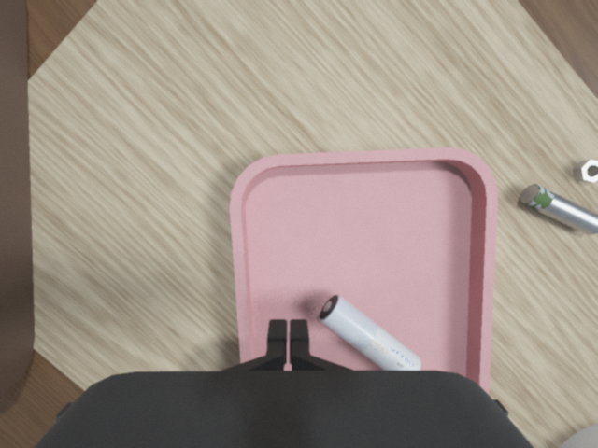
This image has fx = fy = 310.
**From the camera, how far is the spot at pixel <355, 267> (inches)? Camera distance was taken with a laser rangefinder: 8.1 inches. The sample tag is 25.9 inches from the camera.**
8.1 inches

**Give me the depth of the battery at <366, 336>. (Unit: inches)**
7.5 inches

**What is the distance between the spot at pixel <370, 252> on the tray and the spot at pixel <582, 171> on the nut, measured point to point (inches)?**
5.7 inches

